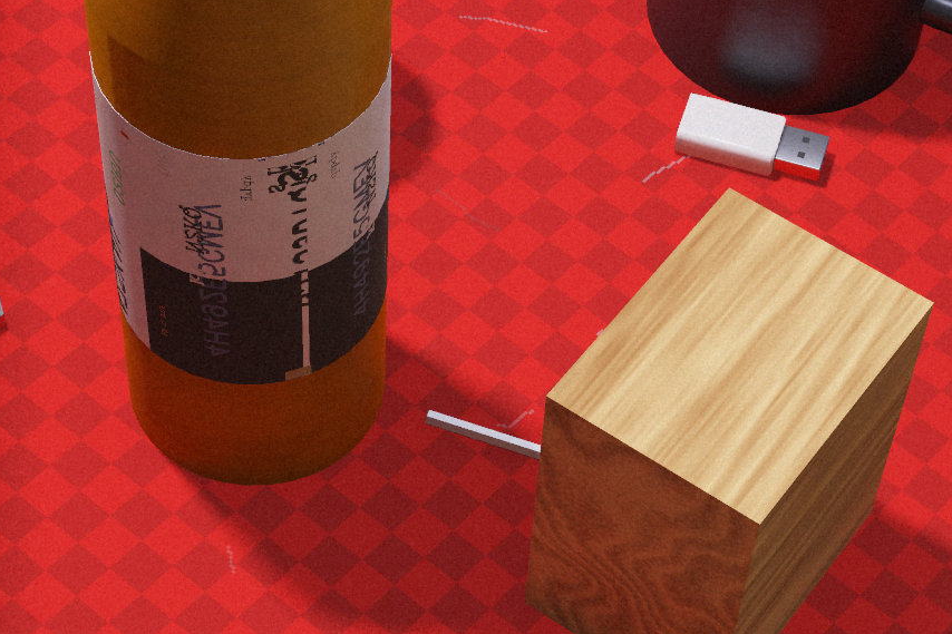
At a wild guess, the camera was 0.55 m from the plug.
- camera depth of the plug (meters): 0.67
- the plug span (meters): 0.04
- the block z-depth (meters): 0.52
